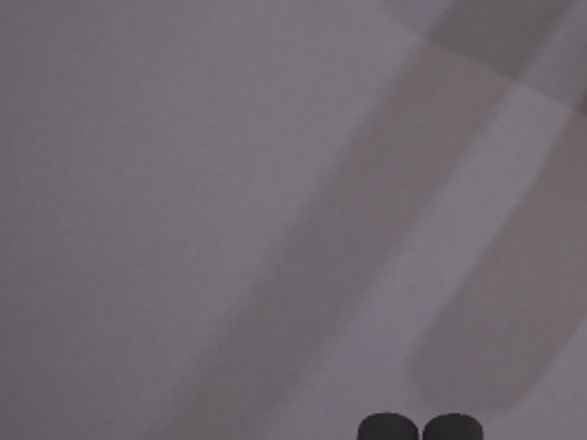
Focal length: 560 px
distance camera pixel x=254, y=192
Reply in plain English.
Pixel x=254, y=192 sits 253 millimetres from the camera.
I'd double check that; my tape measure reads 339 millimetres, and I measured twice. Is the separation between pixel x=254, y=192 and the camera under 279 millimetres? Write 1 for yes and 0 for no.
0
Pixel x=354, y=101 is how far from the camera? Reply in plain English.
Pixel x=354, y=101 is at a depth of 314 millimetres.
